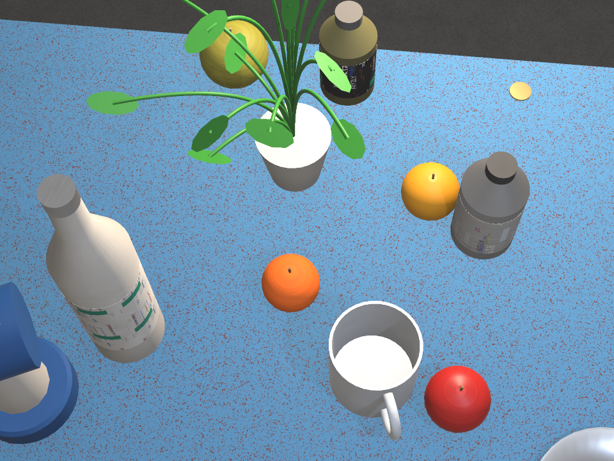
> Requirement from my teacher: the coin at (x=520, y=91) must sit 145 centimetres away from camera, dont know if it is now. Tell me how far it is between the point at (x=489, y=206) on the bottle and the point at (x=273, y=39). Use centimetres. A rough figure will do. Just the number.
142
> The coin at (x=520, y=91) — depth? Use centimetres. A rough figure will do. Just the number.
115
